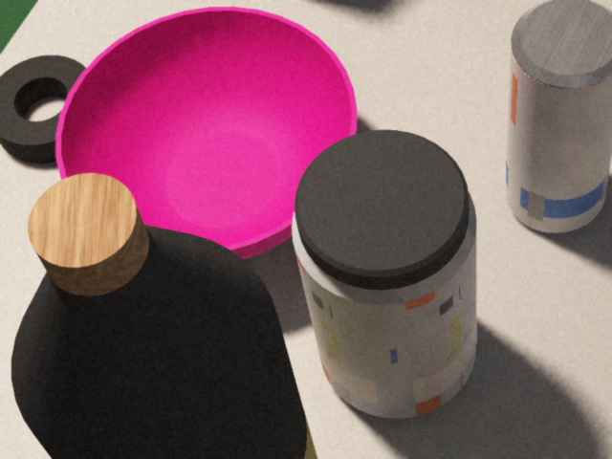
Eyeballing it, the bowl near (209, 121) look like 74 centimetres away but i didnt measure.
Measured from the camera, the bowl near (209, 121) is 75 centimetres away.
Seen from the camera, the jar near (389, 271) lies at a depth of 52 centimetres.
